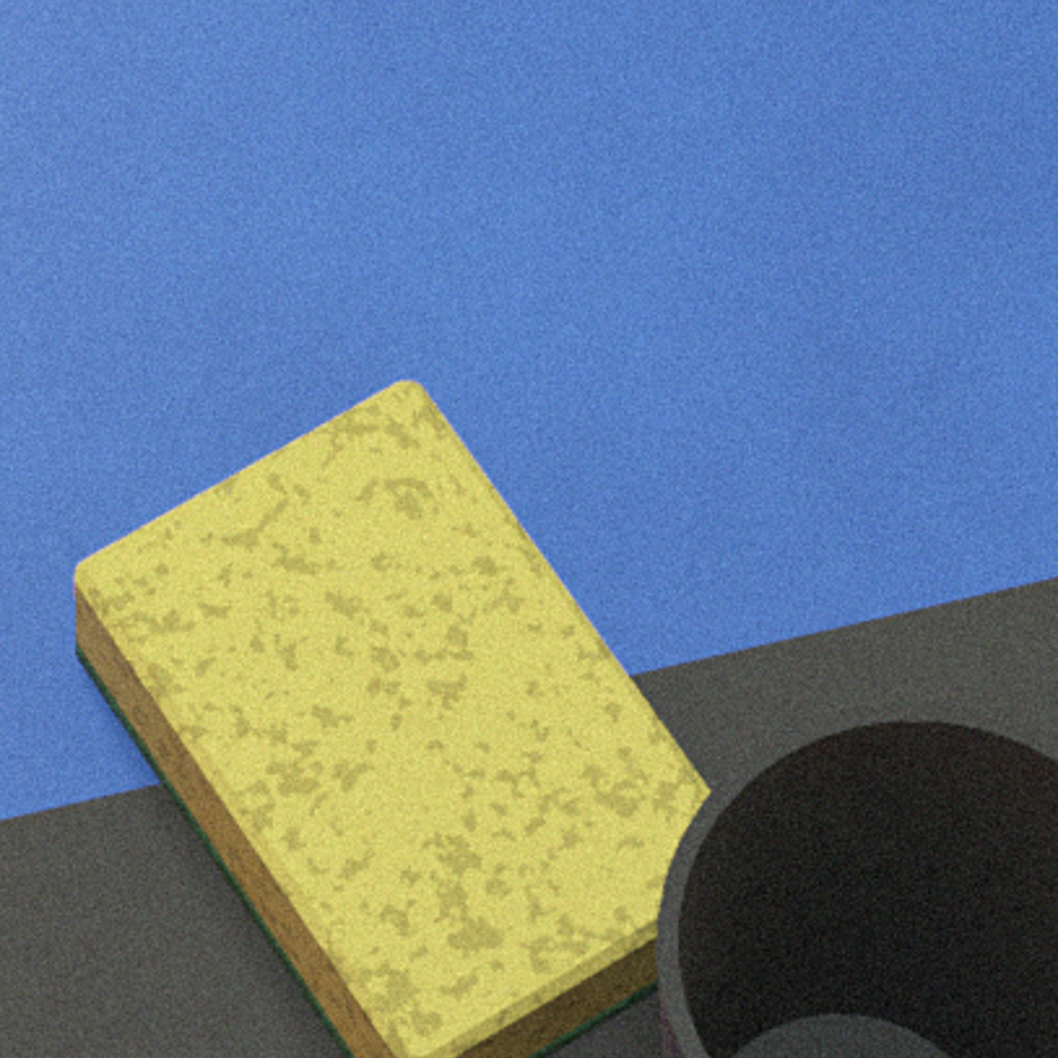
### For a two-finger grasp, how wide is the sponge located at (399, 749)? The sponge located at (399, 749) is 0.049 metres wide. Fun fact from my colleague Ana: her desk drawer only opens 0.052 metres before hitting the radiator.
0.049 metres.

